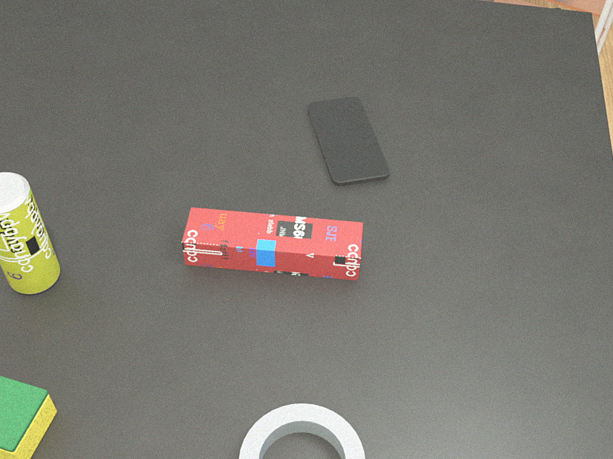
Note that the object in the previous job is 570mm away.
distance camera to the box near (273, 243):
787mm
